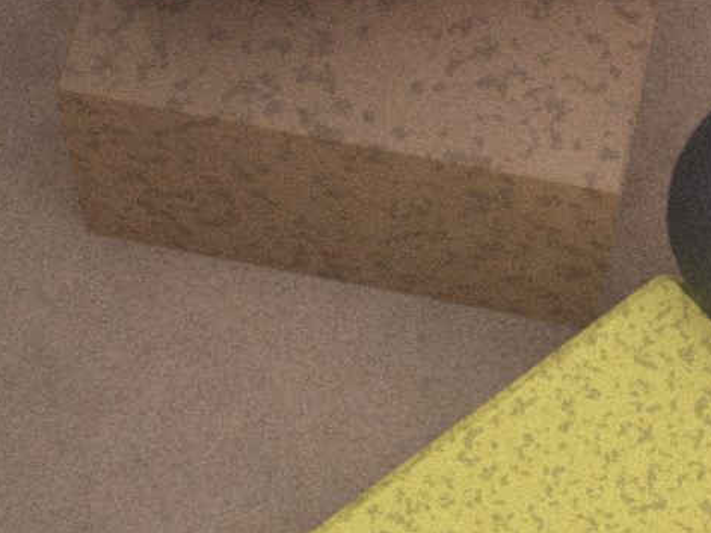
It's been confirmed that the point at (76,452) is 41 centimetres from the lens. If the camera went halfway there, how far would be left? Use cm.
20.5 centimetres
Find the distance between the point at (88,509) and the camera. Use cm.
40.6 centimetres
